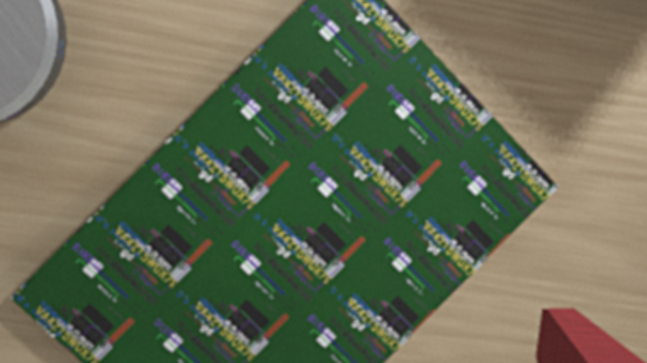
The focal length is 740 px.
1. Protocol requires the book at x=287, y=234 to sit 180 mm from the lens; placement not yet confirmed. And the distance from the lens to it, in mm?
Approximately 370 mm.
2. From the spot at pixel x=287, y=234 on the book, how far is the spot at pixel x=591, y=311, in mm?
Approximately 174 mm.
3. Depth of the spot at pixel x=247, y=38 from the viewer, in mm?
Approximately 365 mm.
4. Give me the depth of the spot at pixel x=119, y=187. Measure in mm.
Approximately 362 mm.
